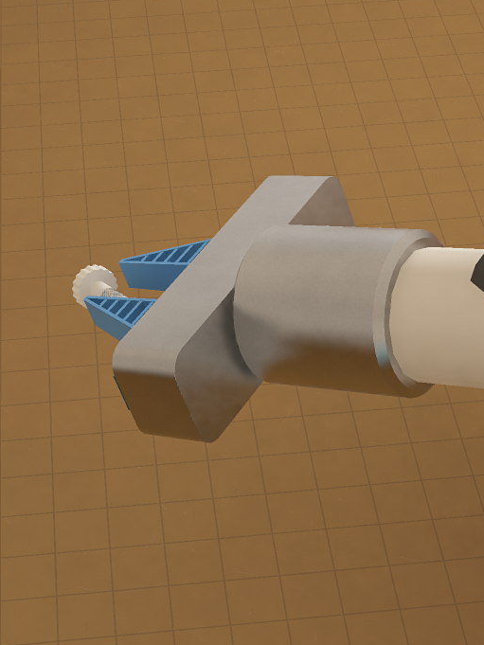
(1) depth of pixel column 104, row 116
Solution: 218.8 cm
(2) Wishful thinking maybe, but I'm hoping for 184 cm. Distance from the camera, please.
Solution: 218.8 cm
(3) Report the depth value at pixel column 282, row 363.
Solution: 60.4 cm
